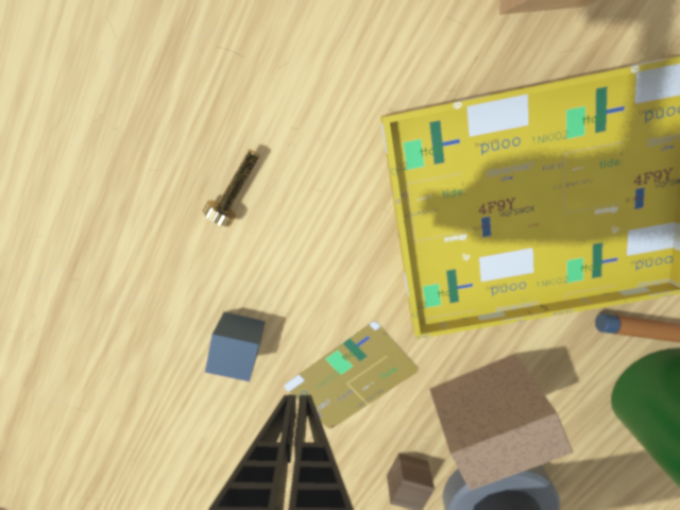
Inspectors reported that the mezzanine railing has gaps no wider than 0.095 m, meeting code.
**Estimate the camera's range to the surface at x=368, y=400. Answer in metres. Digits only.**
0.313

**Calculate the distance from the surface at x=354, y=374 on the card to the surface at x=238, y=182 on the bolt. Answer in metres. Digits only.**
0.16

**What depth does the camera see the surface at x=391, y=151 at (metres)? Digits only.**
0.236

